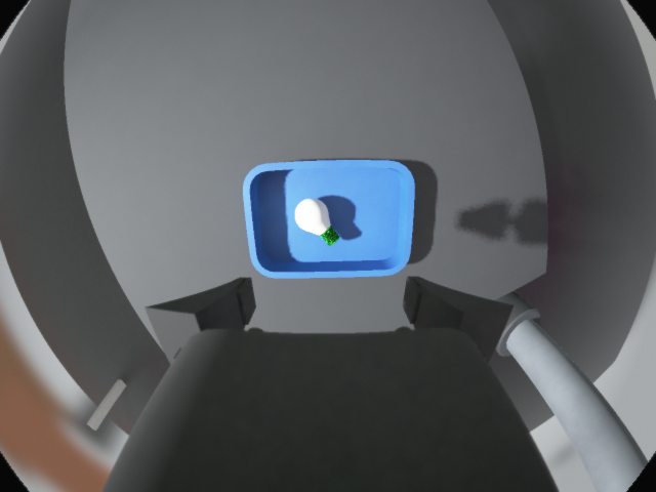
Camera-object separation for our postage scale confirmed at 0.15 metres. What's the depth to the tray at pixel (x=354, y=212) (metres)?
It's roughly 0.221 metres from the lens.
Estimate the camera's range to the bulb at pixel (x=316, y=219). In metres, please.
Its depth is about 0.195 metres.
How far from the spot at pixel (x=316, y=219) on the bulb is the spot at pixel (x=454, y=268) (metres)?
The distance is about 0.166 metres.
